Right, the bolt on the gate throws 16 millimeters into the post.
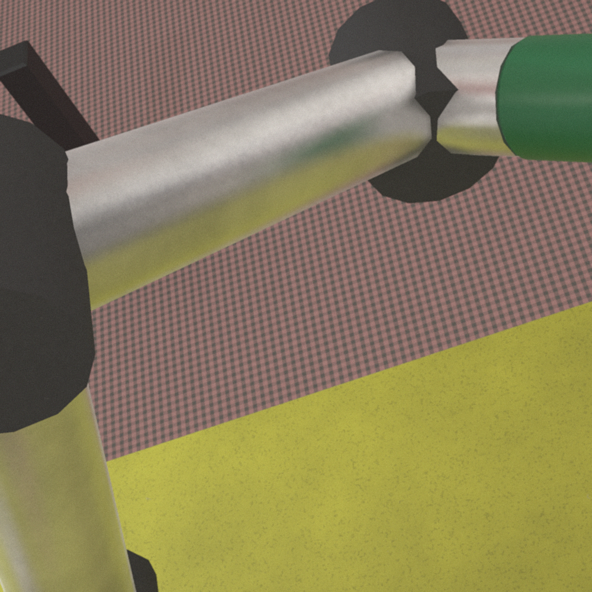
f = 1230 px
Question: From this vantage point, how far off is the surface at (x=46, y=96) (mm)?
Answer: 1795 millimeters

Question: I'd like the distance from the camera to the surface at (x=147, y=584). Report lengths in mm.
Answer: 658 millimeters

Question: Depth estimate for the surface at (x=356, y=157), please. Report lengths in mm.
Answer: 566 millimeters

